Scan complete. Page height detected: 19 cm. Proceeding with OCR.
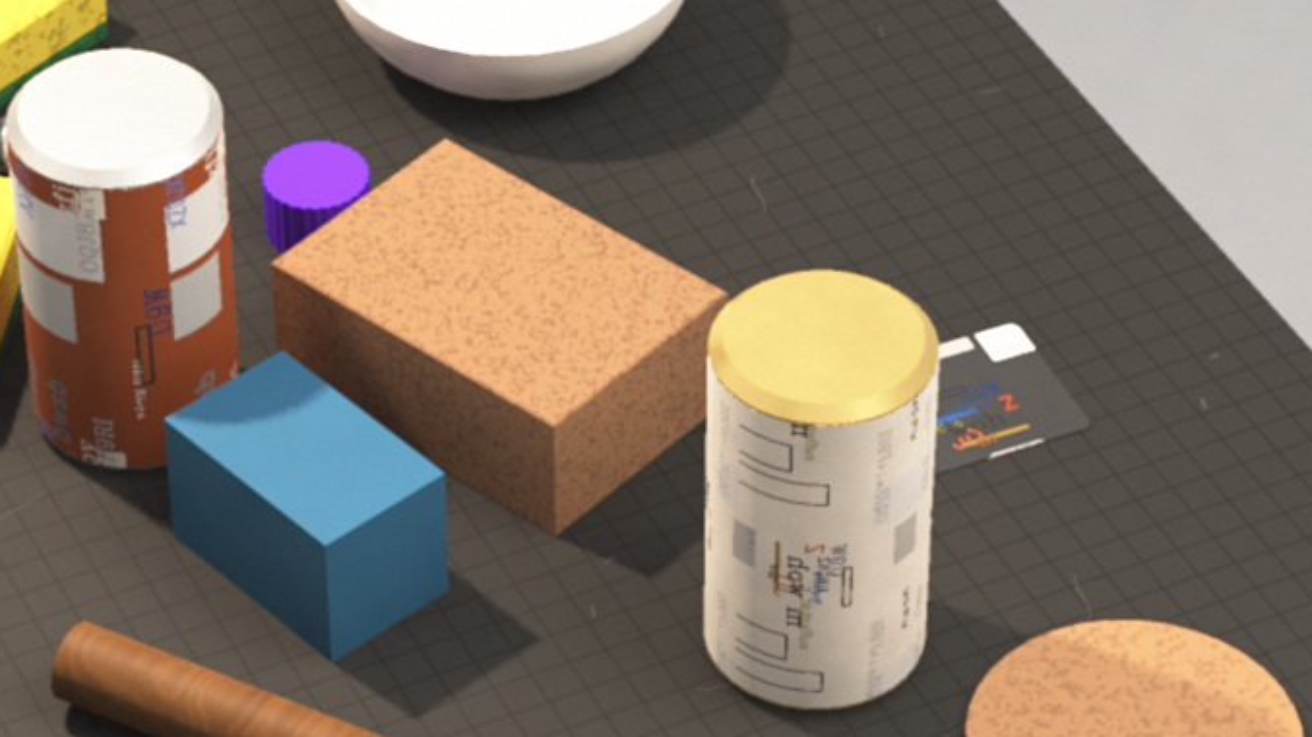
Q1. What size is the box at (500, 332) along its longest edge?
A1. 13 cm

